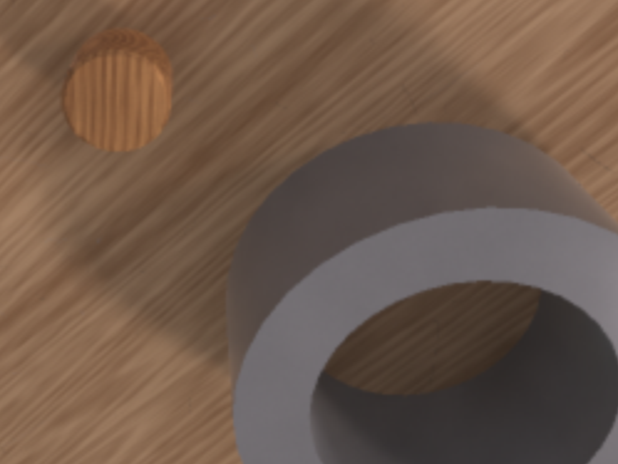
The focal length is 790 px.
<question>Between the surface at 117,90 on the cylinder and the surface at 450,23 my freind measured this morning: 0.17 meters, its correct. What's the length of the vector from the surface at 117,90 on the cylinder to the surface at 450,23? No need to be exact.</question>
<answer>0.17 meters</answer>
